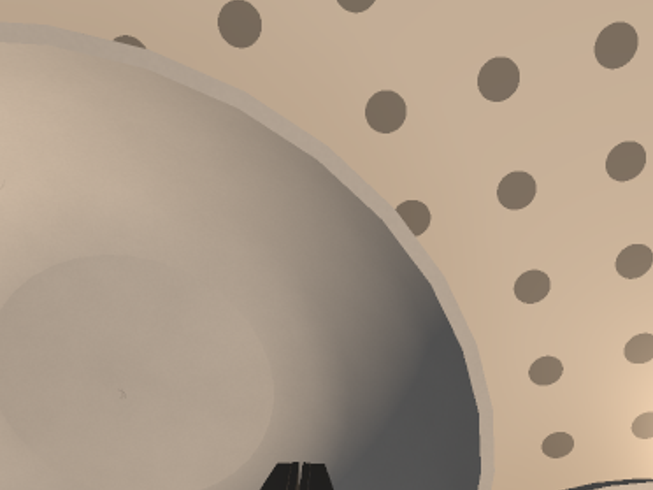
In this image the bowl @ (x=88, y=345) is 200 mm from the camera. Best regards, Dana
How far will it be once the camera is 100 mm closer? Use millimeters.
100

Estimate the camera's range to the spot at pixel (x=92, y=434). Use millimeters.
211

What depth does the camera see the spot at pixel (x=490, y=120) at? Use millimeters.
178

